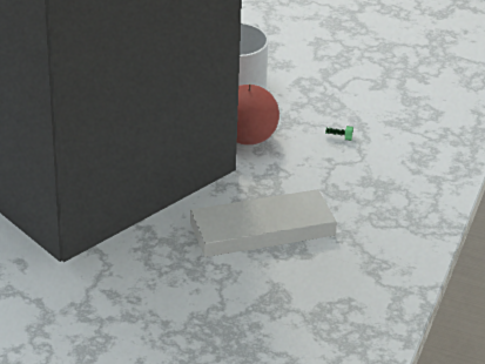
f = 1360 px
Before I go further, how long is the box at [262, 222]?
~0.5 ft.
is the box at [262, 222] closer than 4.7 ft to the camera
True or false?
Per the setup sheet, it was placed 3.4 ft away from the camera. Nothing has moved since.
True.
